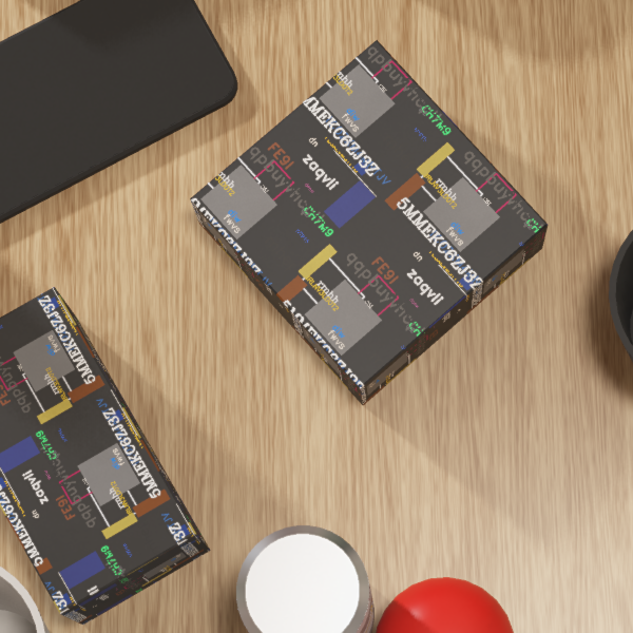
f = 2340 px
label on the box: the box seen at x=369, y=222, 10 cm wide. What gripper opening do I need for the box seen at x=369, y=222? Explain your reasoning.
Actual span ≈ 10.0 cm (from the question)
There's nothing to calculate: the width is 10.0 cm.
